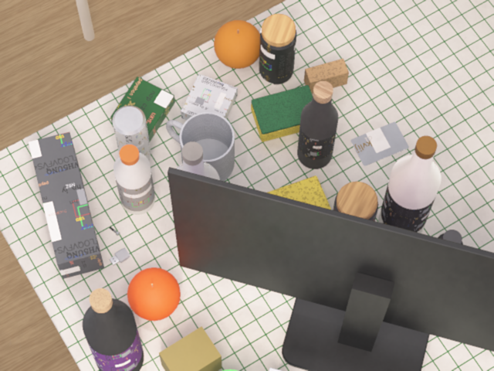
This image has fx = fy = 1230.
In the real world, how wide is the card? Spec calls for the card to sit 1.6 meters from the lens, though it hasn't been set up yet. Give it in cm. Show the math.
Depth ≈ 209.3 cm
Edge pixels: (374, 129), (385, 157)
Apparent size = sqrt((385 - 374)^2 + (157 - 129)^2) = 30 px
True size = depth * apparent size / focal length = 209.3 * 30 / 1230 = 5.1 cm
